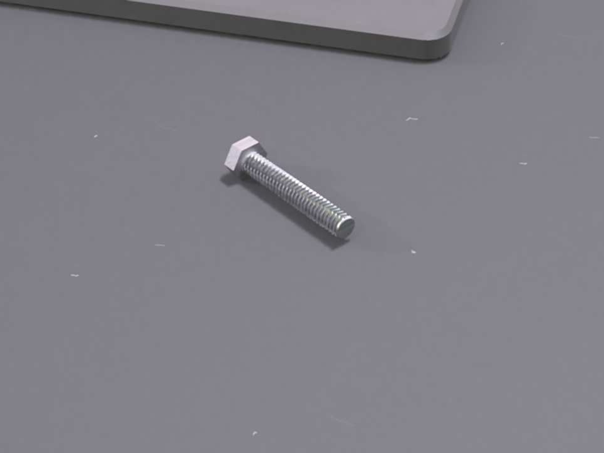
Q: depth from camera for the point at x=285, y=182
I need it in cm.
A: It's about 56.4 cm away.
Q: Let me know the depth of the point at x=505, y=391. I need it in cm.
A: 50.2 cm.
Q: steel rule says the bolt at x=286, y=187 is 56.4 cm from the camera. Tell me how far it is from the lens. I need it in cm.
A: 56.4 cm, as you mentioned.
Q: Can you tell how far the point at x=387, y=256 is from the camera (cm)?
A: 55 cm.
